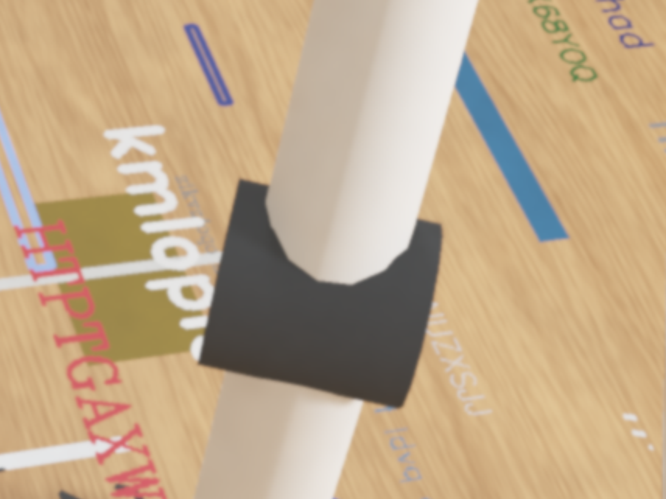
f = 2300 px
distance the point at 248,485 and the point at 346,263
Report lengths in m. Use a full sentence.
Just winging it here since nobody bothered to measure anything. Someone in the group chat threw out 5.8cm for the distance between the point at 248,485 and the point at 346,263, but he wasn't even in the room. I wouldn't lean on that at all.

The direct distance between the point at 248,485 and the point at 346,263 works out to 0.106 m.

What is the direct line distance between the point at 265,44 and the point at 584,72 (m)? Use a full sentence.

Going straight from the point at 265,44 to the point at 584,72 covers 0.16 m.

